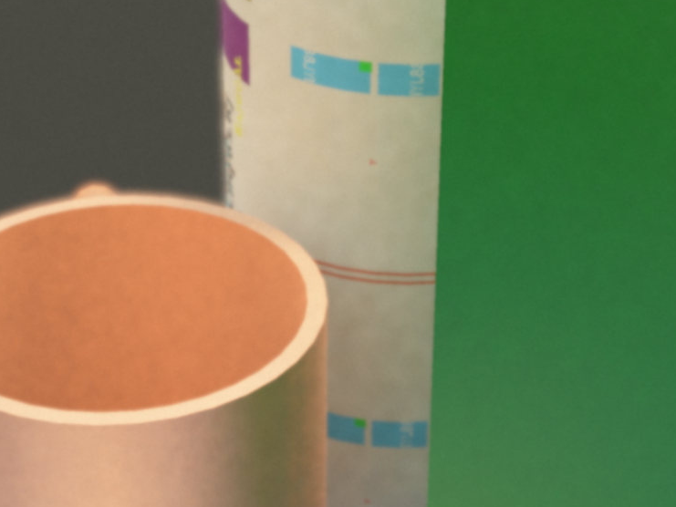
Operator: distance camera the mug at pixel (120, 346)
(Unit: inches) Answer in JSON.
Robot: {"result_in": 14.8}
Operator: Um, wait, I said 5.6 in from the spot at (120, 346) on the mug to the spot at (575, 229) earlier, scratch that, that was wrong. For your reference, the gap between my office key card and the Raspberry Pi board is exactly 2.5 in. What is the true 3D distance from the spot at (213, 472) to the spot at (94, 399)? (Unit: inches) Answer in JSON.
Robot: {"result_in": 2.7}
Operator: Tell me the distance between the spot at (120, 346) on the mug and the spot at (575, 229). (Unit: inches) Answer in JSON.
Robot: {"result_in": 5.2}
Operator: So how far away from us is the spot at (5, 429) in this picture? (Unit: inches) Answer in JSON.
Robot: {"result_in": 12.2}
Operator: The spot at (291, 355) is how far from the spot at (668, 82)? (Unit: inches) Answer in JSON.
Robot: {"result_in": 3.6}
